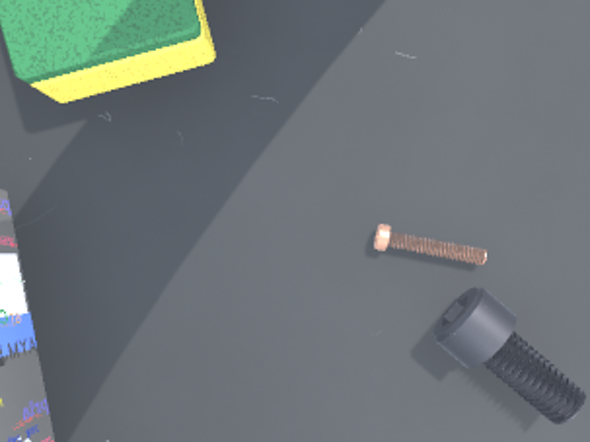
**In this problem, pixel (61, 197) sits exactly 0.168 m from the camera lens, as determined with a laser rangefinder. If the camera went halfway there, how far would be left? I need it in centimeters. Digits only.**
8.4

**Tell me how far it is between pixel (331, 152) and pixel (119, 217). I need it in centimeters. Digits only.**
7.3

